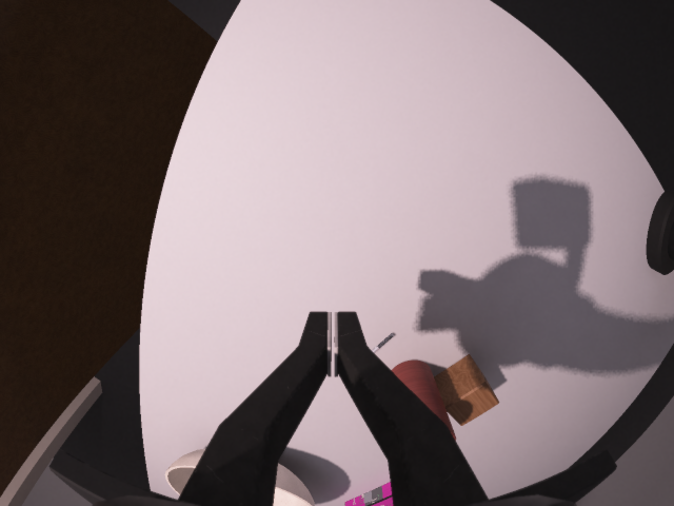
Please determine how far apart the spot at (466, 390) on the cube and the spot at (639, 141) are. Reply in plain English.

Approximately 142.8 centimetres.

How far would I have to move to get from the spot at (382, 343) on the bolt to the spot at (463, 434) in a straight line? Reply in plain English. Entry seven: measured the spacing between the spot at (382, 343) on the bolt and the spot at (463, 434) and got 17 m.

I think there's been a mix-up: it looks like 16.8 centimetres, not 17 m.

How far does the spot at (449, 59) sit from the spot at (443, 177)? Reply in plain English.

My estimate is 7.5 centimetres.

